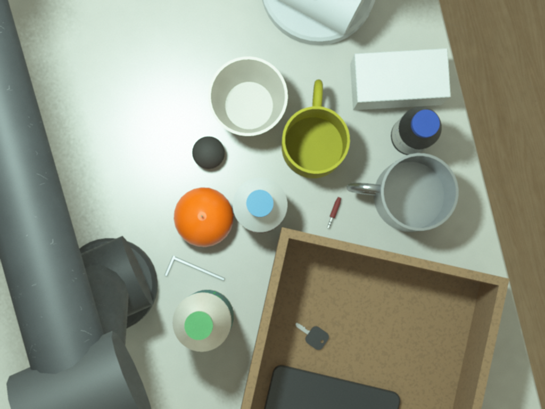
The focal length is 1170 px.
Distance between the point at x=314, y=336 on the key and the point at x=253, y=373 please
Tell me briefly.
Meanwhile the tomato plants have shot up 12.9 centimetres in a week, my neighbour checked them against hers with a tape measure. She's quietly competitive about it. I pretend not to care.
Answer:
About 13.9 centimetres, straight-line.
